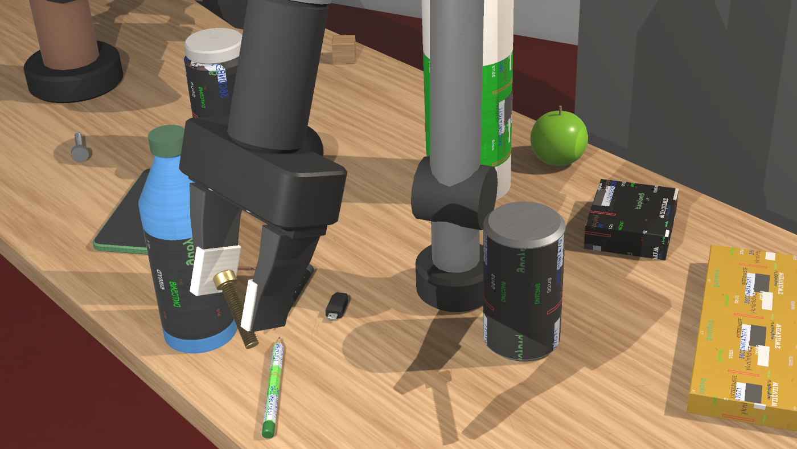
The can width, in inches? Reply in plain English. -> roughly 2.5 inches
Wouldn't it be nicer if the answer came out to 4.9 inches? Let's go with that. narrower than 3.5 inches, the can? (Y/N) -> Y
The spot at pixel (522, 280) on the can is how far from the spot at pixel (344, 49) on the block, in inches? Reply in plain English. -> approx 24.5 inches
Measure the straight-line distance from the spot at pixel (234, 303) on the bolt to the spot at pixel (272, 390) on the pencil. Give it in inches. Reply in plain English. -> About 12.2 inches apart.
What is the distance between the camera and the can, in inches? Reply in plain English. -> 35.7 inches or so.
